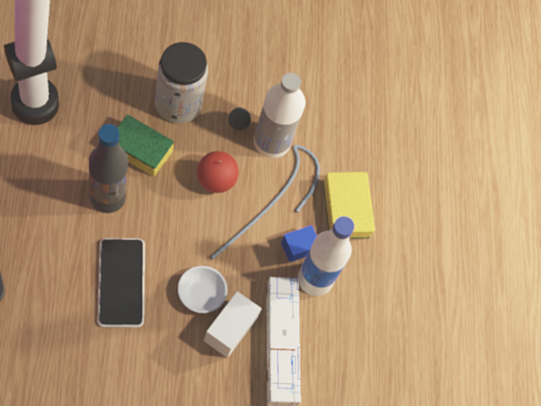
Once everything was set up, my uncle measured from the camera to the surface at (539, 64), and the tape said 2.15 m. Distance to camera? 2.15 m
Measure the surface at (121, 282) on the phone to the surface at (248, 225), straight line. 0.25 m
